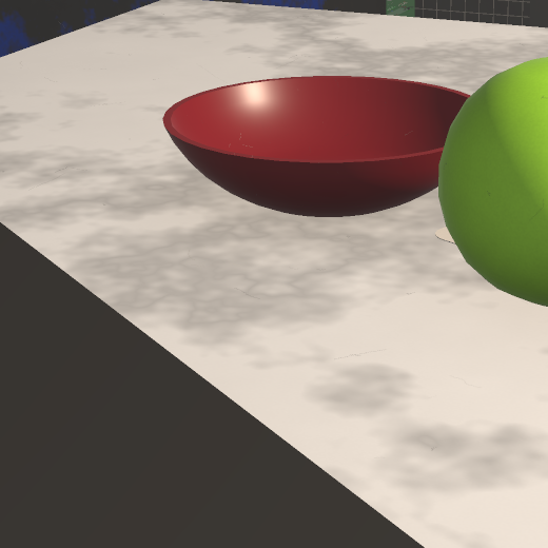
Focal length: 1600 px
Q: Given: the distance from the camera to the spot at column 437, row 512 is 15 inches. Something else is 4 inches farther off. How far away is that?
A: 19 inches
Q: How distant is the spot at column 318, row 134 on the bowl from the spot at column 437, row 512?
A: 11.5 inches
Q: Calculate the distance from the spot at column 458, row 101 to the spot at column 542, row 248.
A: 6.9 inches
